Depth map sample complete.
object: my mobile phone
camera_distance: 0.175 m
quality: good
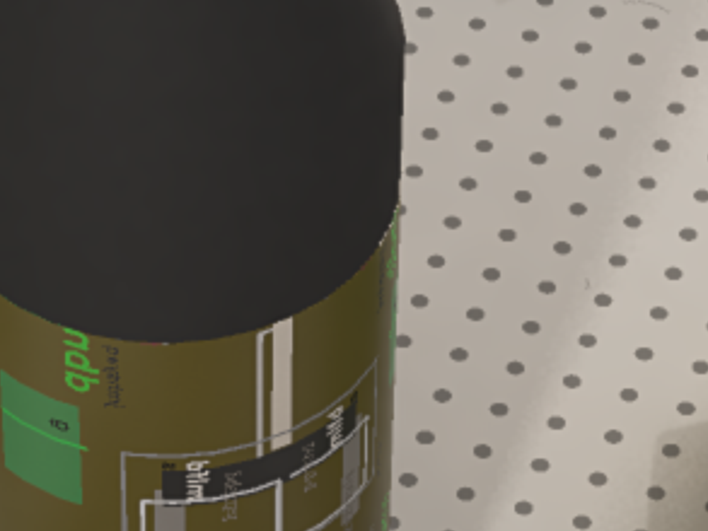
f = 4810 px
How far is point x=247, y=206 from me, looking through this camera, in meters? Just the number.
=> 0.58
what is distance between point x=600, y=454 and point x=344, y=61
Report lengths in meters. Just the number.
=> 0.169
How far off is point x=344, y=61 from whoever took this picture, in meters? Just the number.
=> 0.582
